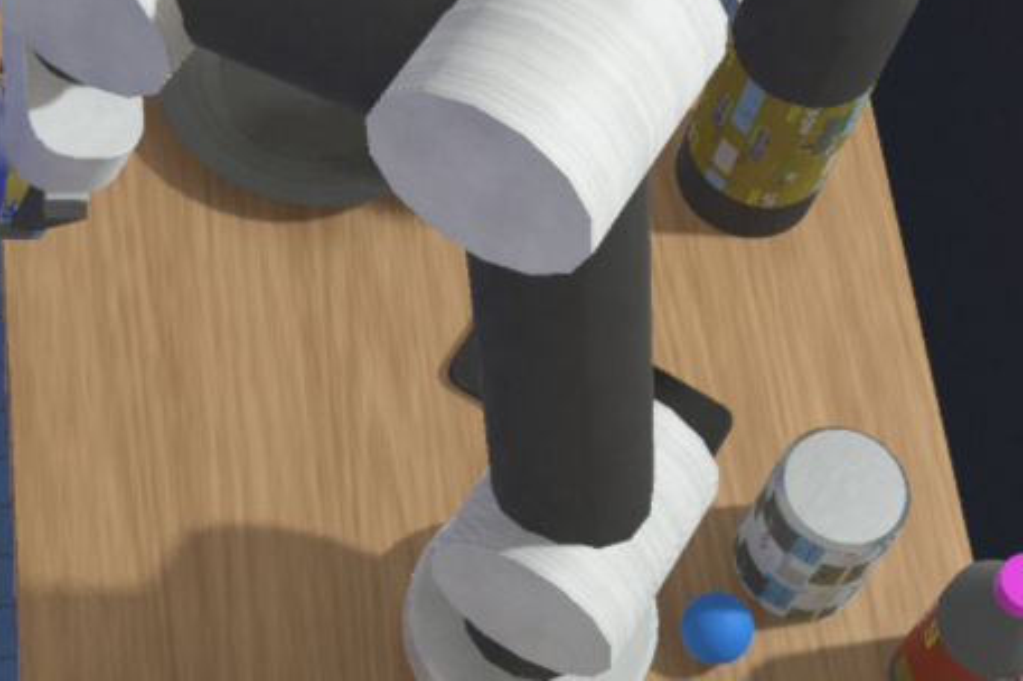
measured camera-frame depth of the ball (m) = 1.53
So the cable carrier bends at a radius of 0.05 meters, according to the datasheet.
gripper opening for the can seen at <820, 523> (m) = 0.07
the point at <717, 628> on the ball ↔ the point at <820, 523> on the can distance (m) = 0.09
